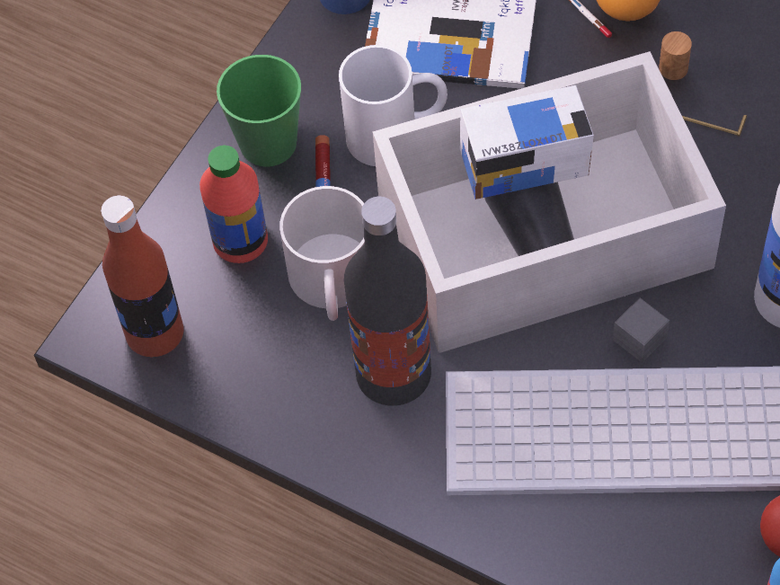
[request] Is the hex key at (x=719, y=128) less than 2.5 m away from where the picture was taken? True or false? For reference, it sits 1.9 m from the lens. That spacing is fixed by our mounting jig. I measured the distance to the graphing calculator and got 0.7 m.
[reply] true
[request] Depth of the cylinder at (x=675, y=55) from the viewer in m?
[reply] 1.9
